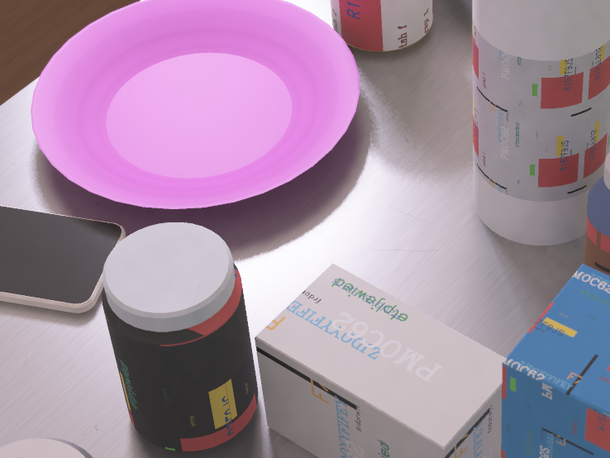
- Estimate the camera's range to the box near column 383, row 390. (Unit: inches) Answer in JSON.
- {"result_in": 35.8}
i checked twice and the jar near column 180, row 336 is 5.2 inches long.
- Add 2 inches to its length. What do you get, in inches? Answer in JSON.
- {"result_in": 7.2}
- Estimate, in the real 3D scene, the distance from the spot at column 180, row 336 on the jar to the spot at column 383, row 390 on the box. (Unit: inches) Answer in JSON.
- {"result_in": 4.3}
